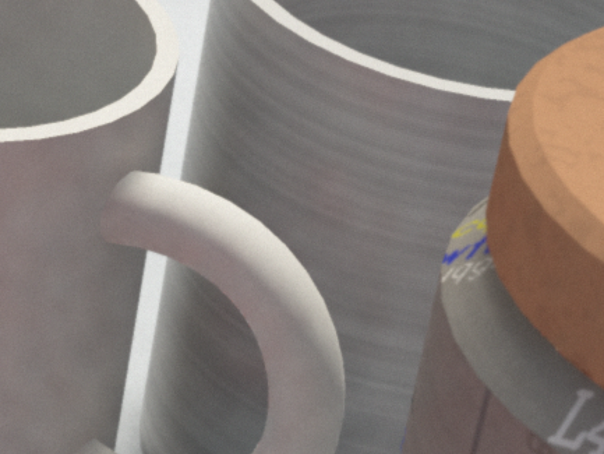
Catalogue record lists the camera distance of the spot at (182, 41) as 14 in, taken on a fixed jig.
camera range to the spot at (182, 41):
14 in
